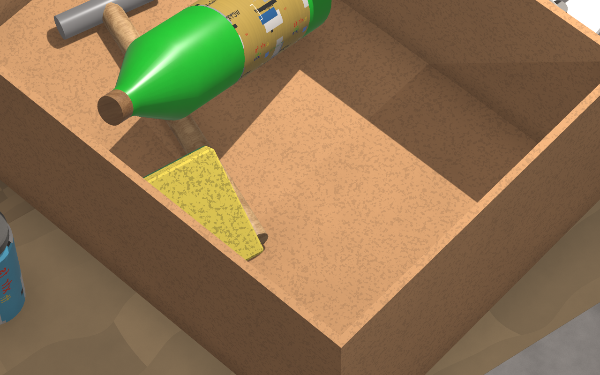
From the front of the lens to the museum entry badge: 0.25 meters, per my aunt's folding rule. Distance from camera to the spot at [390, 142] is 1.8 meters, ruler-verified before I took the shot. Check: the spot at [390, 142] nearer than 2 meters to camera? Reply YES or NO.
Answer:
YES.
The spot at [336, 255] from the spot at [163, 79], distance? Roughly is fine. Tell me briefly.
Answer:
0.2 meters
